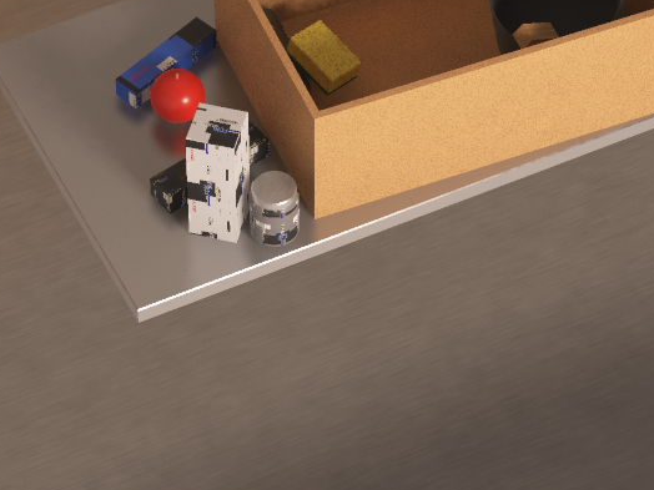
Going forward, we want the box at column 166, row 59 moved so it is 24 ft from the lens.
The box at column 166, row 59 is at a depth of 18 ft.
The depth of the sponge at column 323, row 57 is 17 ft.
